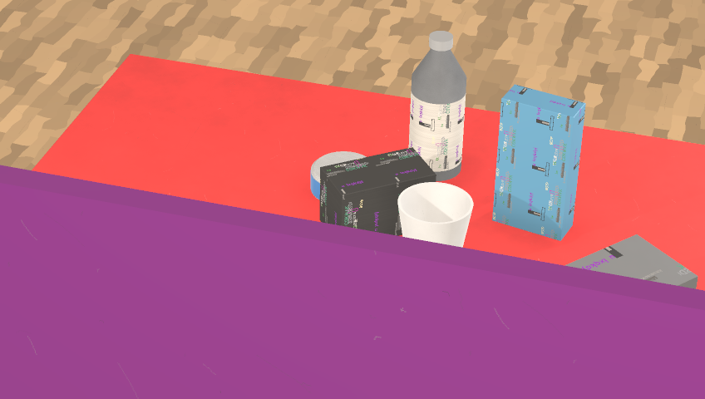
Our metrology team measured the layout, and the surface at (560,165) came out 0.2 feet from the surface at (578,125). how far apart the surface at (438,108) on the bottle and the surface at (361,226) Around 0.7 feet
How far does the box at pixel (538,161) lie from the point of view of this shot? Around 7.4 feet
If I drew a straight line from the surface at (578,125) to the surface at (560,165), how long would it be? 0.2 feet
